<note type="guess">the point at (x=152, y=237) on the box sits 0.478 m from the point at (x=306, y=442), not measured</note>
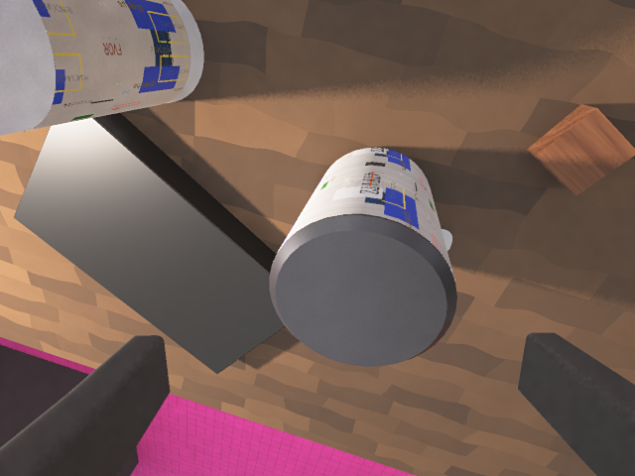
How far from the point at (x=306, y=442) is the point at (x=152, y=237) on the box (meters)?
~1.505 m
